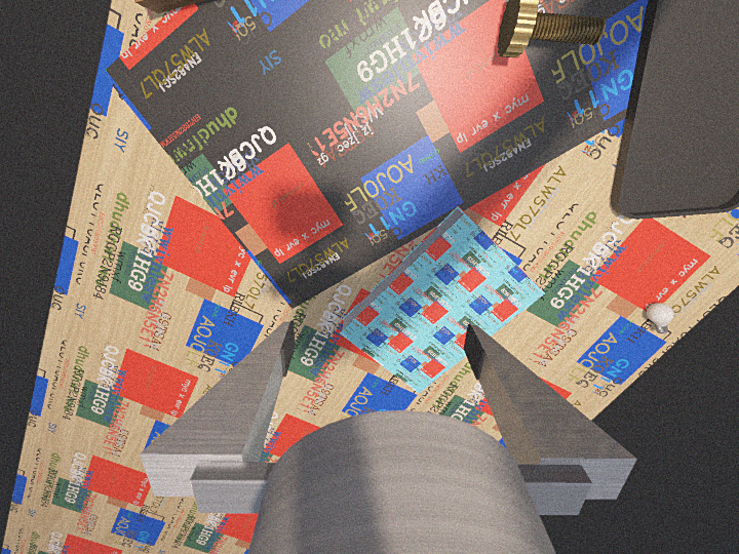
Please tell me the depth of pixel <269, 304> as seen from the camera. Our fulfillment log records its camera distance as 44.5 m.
That 44.5 m doesn't fit this picture. I'd estimate 44.5 cm.
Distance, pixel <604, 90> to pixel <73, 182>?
Close to 152 cm.
